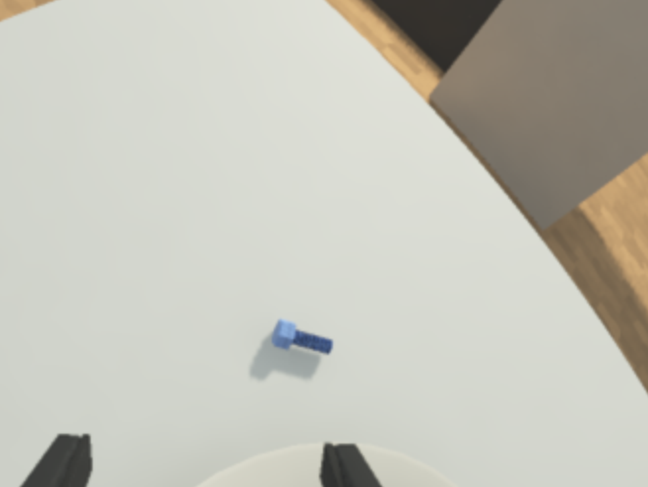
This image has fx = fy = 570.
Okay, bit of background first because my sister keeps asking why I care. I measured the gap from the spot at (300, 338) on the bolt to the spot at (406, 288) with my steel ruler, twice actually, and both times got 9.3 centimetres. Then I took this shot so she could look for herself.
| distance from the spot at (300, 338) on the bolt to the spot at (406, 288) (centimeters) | 9.3 |
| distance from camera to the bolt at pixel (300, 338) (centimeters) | 32.1 |
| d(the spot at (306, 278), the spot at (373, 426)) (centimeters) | 9.9 |
